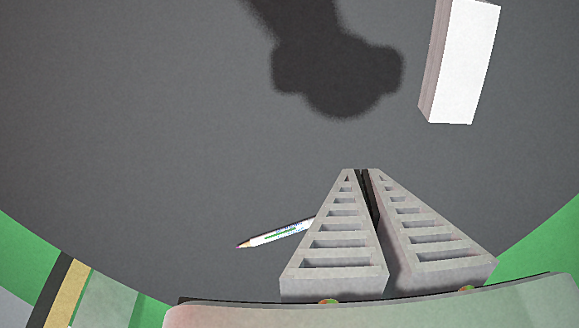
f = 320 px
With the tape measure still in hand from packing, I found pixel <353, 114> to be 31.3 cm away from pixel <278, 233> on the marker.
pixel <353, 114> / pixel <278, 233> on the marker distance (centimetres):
31.3
